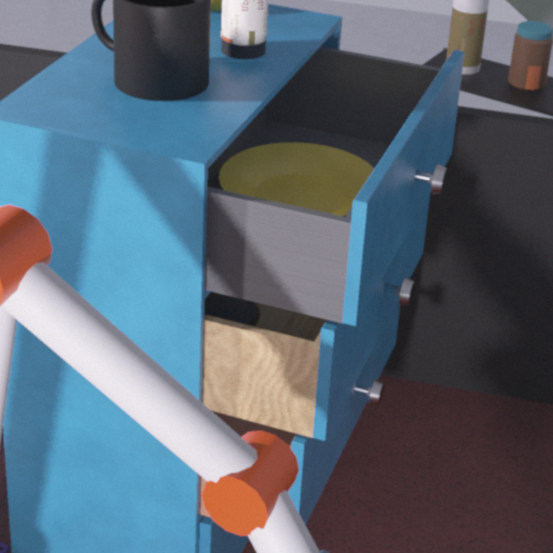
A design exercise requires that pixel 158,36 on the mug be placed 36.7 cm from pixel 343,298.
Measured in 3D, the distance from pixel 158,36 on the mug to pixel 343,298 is 28.3 cm.
